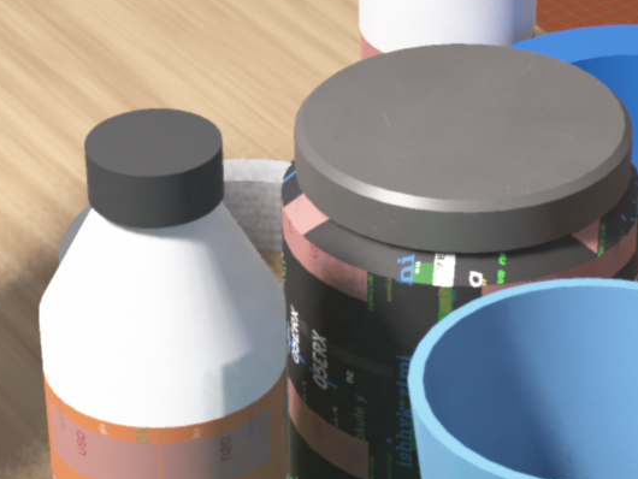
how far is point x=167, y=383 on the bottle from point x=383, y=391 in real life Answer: 0.081 metres.
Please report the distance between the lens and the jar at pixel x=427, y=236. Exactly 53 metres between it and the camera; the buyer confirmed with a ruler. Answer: About 0.618 metres, going by the photo. Is 53 metres a typo?
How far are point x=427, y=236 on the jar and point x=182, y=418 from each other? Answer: 0.077 metres.
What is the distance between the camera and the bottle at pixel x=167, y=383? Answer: 0.576 metres.
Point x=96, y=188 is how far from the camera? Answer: 0.571 metres.
